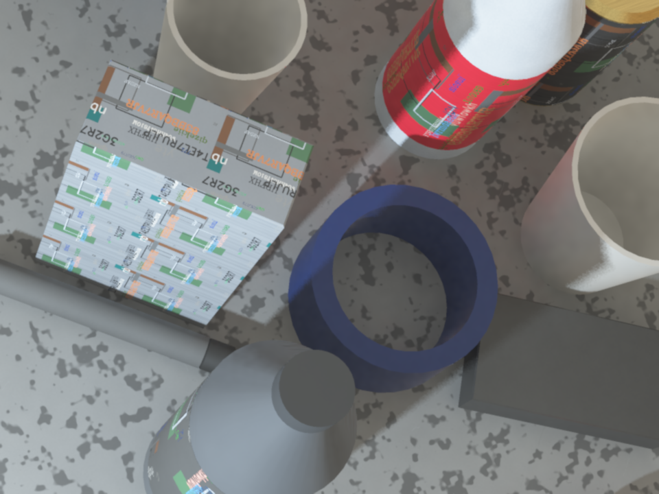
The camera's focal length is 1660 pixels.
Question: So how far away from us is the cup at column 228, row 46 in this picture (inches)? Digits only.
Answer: 34

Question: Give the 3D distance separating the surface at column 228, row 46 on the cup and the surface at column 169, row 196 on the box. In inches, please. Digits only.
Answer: 7.5

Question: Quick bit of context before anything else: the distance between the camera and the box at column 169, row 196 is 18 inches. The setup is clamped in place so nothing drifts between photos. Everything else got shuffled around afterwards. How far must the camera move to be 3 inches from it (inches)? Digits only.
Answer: 15

